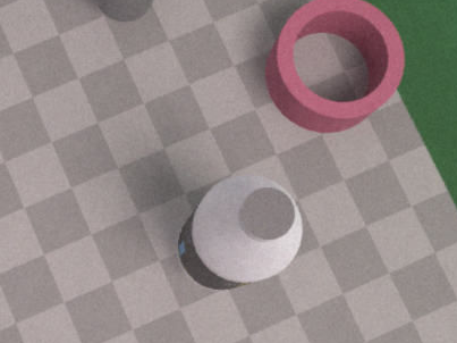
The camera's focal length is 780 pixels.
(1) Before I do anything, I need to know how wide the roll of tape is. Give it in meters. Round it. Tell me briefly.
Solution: For the roll of tape, the width is 0.11 meters.
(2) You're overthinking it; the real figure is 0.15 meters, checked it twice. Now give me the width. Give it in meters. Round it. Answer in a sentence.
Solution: The true width of the roll of tape is 0.15 meters.
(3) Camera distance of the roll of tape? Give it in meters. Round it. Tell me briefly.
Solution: The depth at the roll of tape is 0.88 meters.
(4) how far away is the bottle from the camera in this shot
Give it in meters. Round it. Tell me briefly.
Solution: The camera is separated from the bottle by 0.62 meters.
